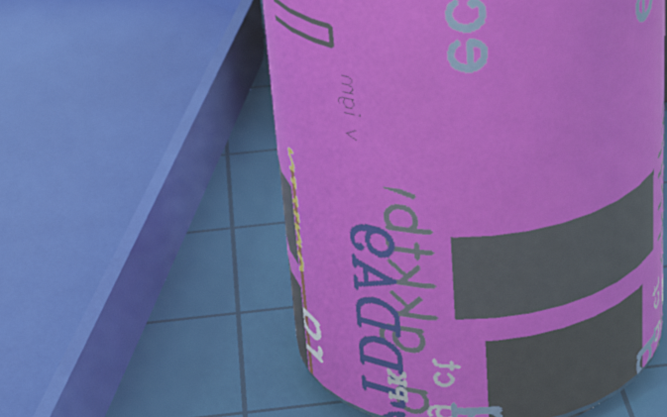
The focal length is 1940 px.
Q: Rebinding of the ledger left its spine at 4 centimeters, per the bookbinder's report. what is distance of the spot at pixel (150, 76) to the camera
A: approximately 51.2 centimeters
